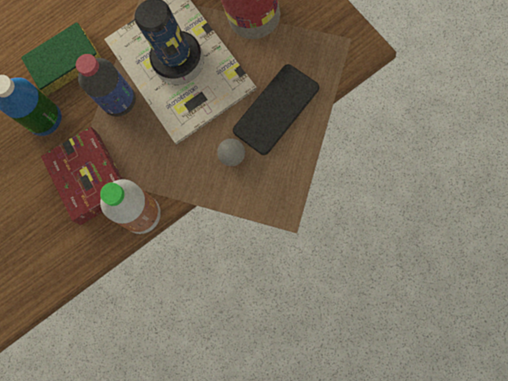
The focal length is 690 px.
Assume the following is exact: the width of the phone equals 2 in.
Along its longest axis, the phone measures 4 in.
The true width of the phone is 2 in.
